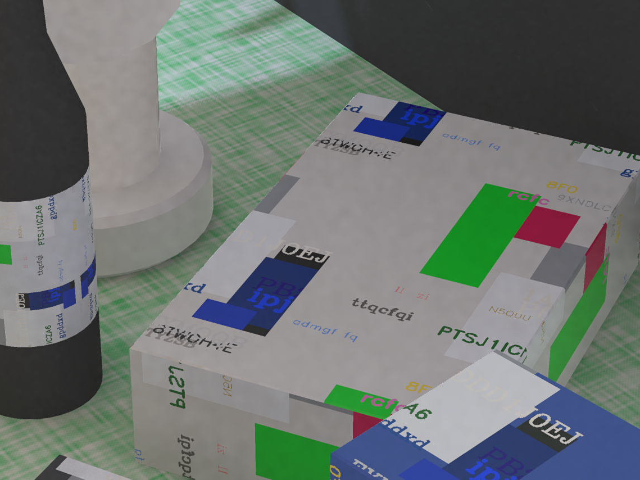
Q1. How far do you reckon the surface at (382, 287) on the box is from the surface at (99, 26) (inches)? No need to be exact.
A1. 7

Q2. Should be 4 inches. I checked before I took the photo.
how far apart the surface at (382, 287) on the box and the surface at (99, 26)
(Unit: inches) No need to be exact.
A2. 4

